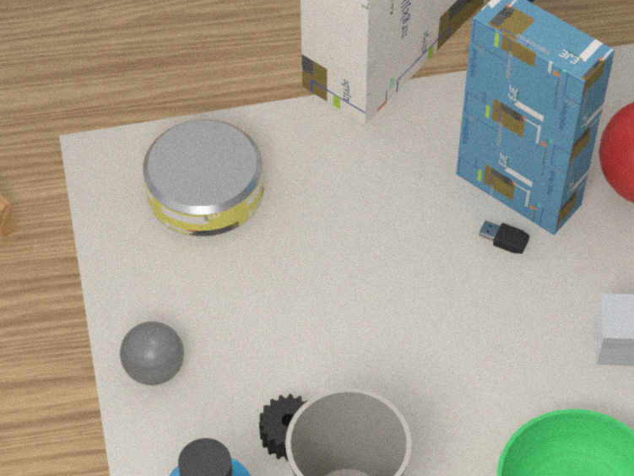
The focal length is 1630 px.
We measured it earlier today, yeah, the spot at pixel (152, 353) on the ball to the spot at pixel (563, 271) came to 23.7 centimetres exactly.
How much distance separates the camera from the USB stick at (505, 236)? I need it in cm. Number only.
92
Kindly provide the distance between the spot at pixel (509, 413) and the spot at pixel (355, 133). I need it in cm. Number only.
20.5
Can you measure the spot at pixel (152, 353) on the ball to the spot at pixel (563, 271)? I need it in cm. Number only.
23.7
